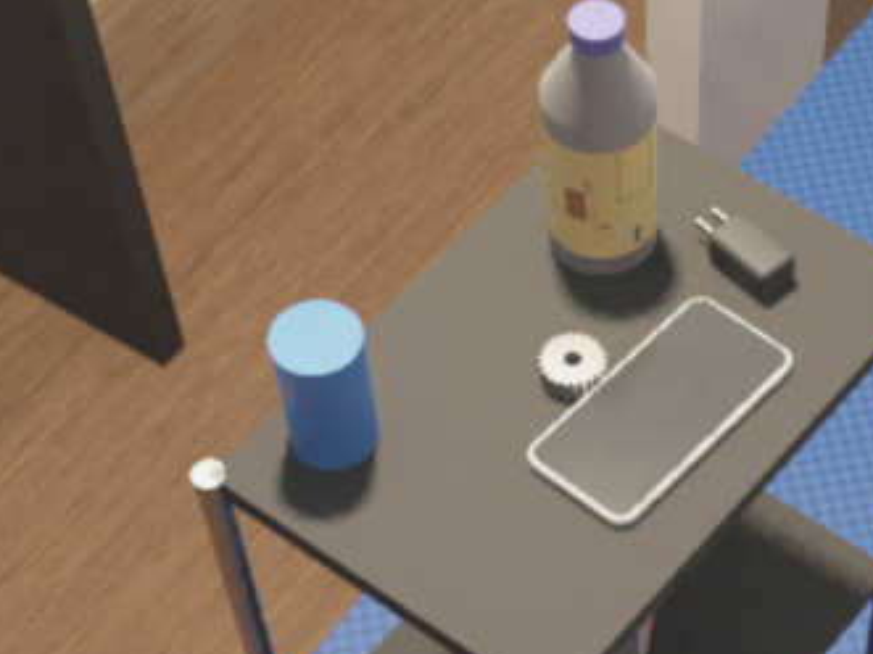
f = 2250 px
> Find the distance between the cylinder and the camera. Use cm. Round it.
120
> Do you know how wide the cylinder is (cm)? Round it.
5
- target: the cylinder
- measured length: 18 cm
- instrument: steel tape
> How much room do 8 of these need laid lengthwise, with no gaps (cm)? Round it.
144
